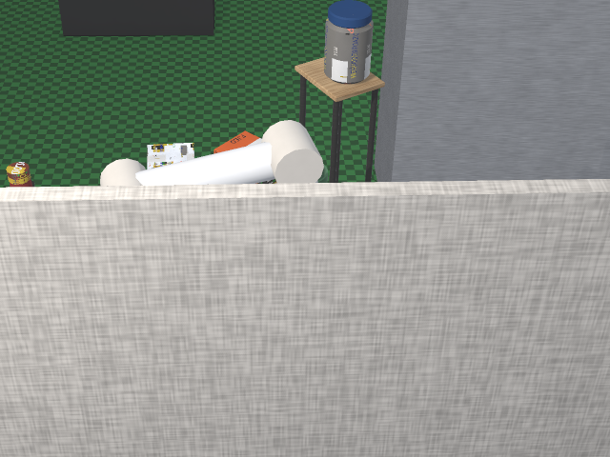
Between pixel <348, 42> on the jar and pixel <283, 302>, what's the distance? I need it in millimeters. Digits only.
525
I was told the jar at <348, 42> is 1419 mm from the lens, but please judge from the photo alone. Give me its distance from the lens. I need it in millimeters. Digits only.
1311
